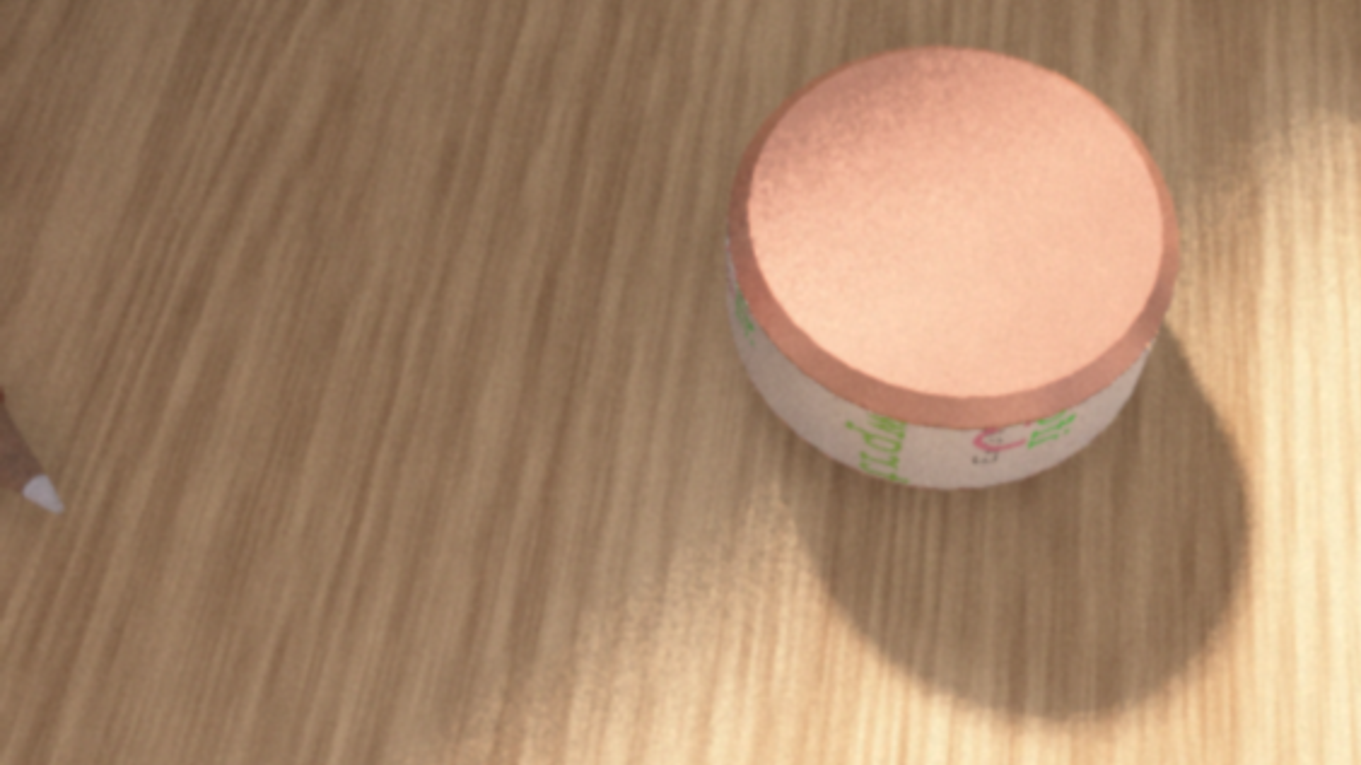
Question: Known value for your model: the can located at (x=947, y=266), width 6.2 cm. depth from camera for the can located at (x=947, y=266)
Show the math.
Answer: Physical size = 6.2 cm, as given
Opposite edges: (727, 267), (1178, 267)
Size in the image = 1178 - 727 = 451 px
Focal length ≈ 1700 px
Depth = focal length * physical size / size in the image = 1700 * 6.2 / 451 = 23.4 cm
